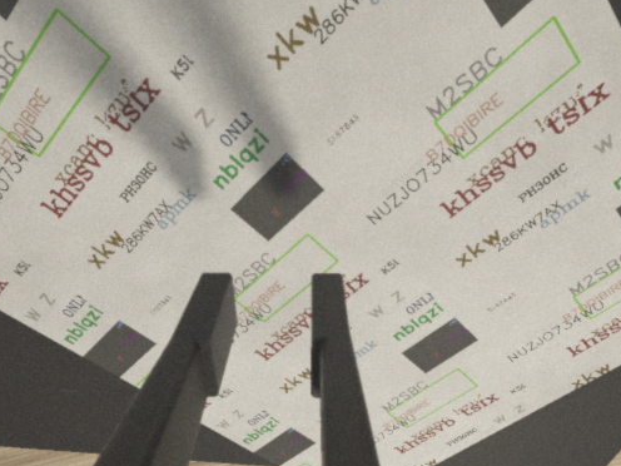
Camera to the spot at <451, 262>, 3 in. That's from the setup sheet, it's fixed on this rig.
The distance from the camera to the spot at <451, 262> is 3 in.
